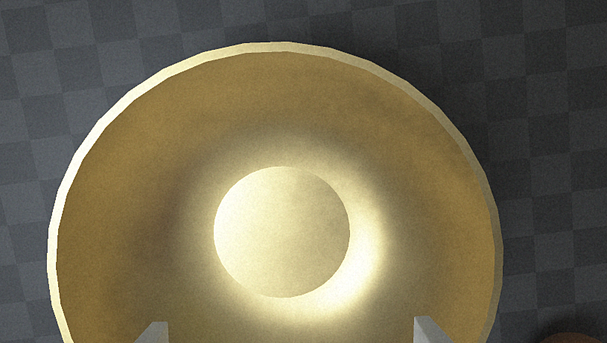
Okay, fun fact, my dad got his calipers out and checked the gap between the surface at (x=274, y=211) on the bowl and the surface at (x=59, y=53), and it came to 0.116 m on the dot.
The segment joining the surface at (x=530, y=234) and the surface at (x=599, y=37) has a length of 0.093 m.
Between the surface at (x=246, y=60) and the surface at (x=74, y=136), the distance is 0.098 m.
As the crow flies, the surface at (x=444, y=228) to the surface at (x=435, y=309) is 0.034 m.
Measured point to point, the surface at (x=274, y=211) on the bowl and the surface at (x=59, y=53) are 0.116 m apart.
